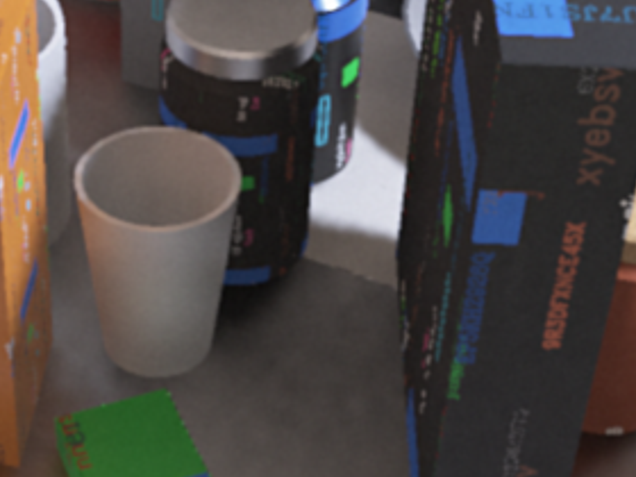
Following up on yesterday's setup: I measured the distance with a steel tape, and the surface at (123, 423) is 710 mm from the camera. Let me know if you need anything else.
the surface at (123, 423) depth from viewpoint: 710 mm
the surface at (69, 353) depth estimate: 767 mm
